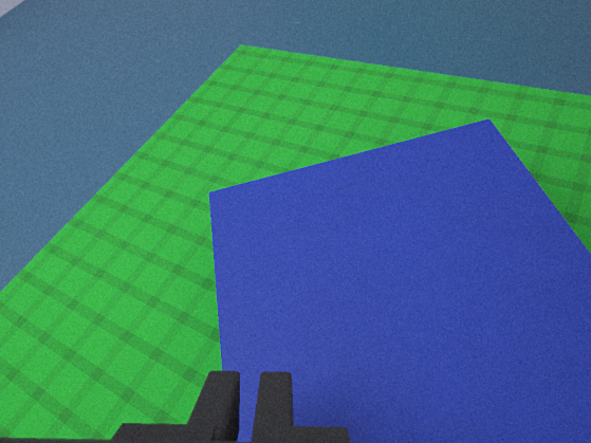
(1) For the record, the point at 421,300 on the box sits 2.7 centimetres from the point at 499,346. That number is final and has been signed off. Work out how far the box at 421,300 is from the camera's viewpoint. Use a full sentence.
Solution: The camera is separated from the box at 421,300 by 15.3 centimetres.
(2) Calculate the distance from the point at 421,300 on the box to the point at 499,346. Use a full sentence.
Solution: The segment joining the point at 421,300 on the box and the point at 499,346 has a length of 2.7 centimetres.
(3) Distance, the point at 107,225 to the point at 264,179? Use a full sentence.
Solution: Measured in 3D, the distance from the point at 107,225 to the point at 264,179 is 10.7 centimetres.
